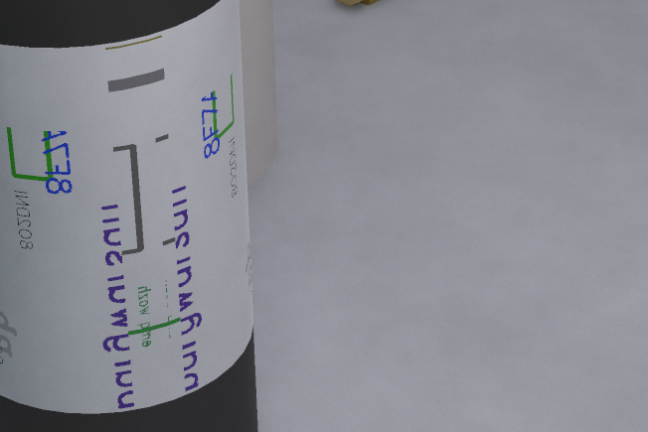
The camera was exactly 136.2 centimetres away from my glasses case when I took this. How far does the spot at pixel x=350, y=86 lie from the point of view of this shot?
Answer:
86.3 centimetres
